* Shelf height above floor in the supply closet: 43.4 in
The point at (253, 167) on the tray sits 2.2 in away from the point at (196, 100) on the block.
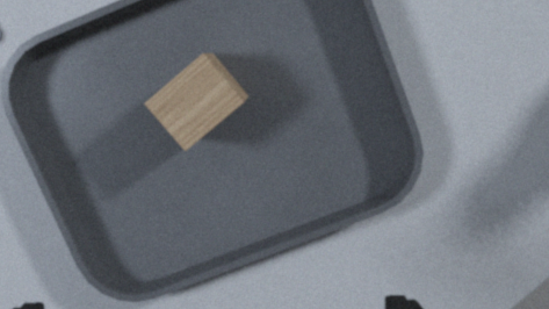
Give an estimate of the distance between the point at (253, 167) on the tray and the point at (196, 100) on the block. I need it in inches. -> It's 2.2 in.
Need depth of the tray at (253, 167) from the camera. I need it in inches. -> Depth: 11.6 in.
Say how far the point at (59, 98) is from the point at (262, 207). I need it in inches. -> 4.4 in
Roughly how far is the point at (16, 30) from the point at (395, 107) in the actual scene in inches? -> 7.3 in
